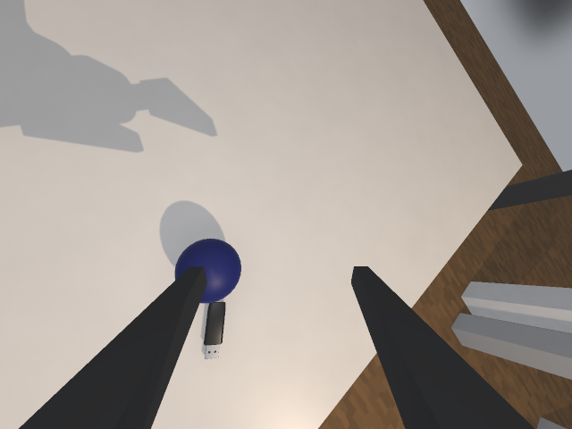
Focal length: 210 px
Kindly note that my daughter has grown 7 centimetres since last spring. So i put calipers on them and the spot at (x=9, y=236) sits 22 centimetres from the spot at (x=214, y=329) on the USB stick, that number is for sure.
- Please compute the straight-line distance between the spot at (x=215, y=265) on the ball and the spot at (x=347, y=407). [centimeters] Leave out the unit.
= 182
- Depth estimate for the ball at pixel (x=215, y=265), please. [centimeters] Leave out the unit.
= 21
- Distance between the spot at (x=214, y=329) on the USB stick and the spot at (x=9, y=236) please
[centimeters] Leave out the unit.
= 22
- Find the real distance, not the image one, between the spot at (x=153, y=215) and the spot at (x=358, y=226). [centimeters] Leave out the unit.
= 30
